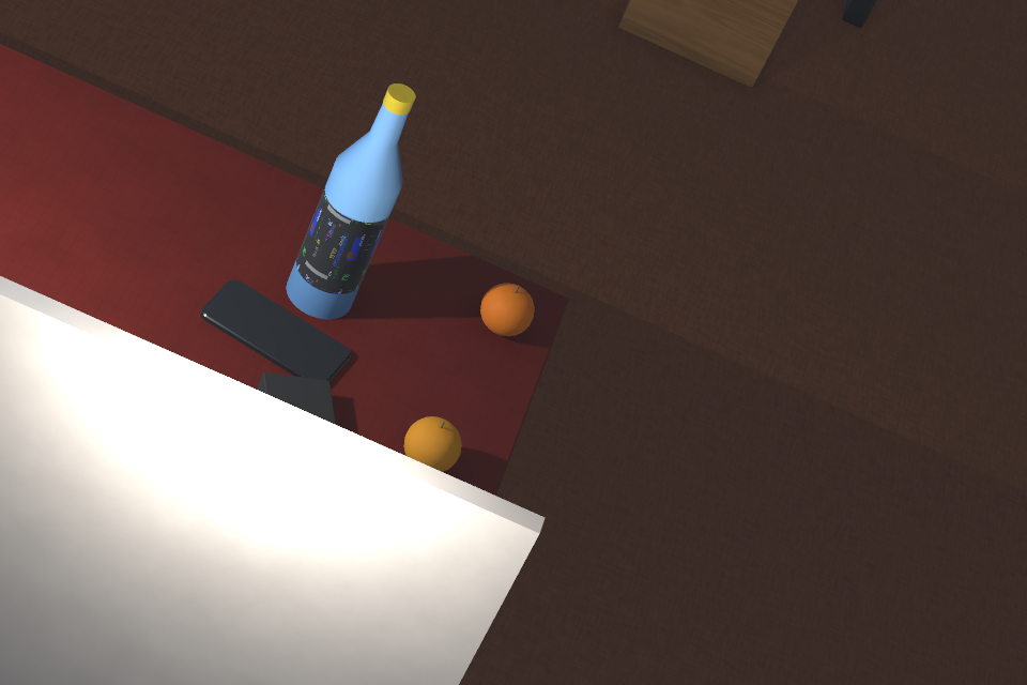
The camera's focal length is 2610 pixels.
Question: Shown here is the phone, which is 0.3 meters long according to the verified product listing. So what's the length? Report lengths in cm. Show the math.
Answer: True size = 30.0 cm (from the question)
So the length is 30.0 cm.
